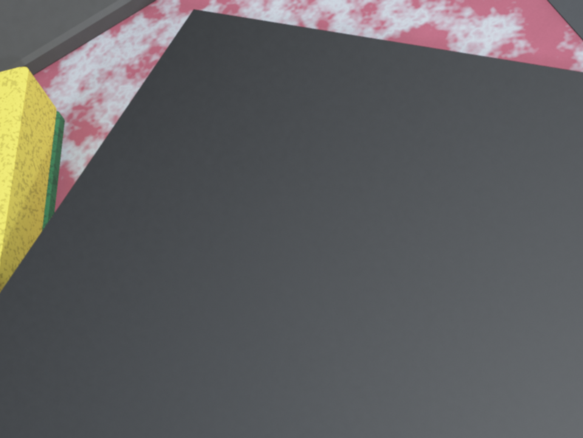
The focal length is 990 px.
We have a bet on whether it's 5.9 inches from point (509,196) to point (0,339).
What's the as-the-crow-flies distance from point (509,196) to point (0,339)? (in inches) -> 5.7 inches
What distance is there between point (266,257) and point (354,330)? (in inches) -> 1.4 inches
